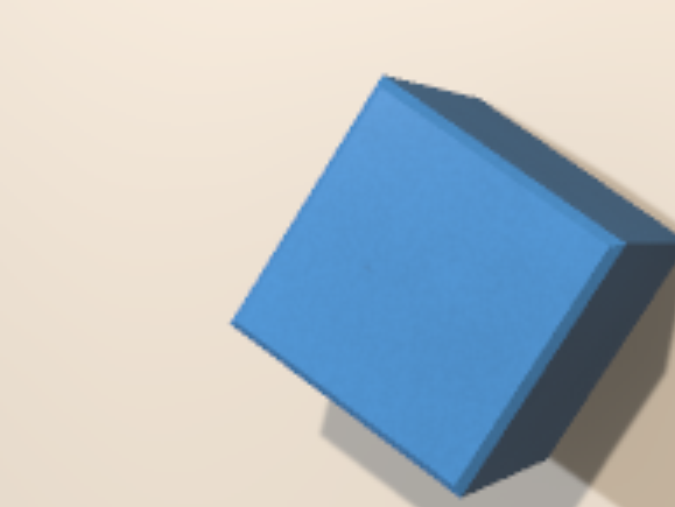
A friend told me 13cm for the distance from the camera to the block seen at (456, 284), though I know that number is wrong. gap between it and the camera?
18cm
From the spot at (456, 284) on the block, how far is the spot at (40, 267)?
8.4cm
